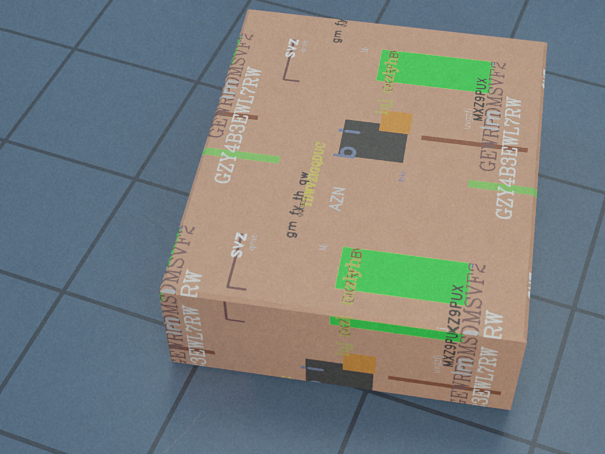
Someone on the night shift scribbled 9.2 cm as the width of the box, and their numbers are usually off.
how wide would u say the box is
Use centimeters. 7.3
